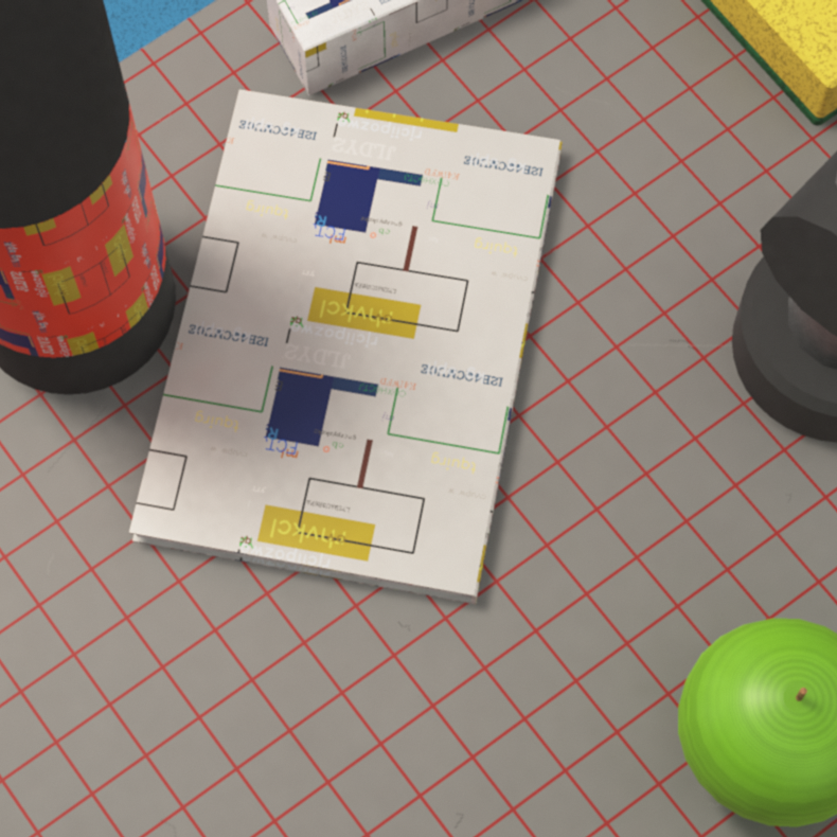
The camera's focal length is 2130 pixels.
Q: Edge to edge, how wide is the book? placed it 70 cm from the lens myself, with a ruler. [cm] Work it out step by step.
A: Depth ≈ 70.0 cm (as stated)
Opposite edges: (185, 310), (518, 373)
Apparent size = √((518 − 185)² + (373 − 310)²) = 339 px
Physical size = depth × apparent size ÷ focal length = 70.0 × 339 ÷ 2130 = 11.1 cm
